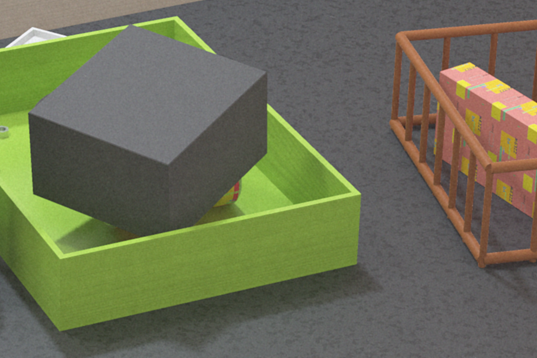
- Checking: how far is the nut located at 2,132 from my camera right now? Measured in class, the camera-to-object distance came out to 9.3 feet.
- 9.3 feet
